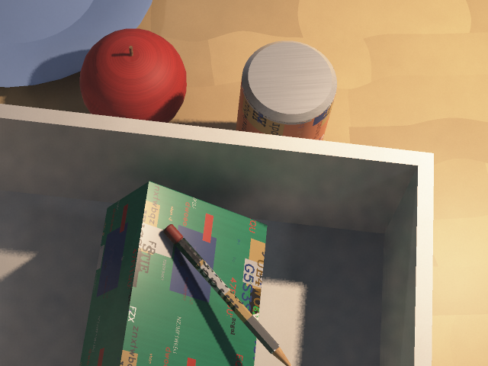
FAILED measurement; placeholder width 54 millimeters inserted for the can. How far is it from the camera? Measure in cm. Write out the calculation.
Real span ≈ 6.5 cm
Endpoints: (241, 83), (334, 93)
Span in pixels = √((334 − 241)² + (93 − 83)²) = 94 px
Focal length ≈ 960 px
Distance = focal length × real span / span in pixels = 960 × 6.5 / 94 = 66.4 cm
